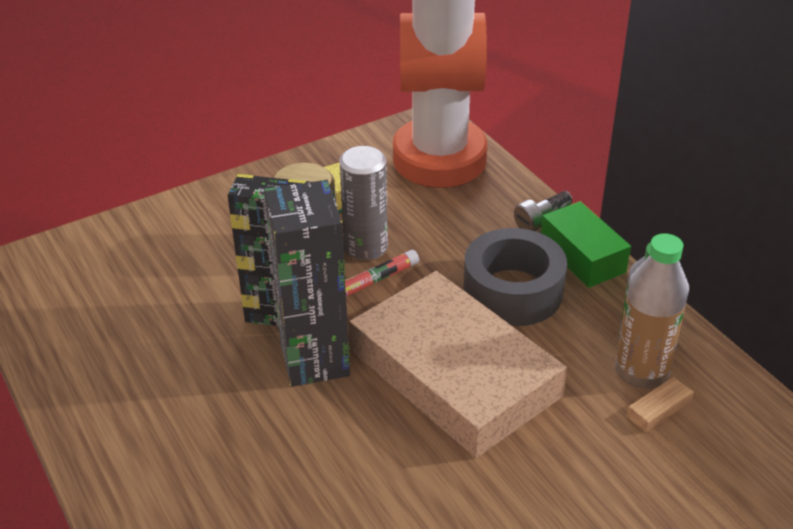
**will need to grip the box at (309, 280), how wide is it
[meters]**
0.071 m.

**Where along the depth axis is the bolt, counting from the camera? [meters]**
1.315 m.

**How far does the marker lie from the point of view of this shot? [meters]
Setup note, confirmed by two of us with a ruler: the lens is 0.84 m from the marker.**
0.84 m.

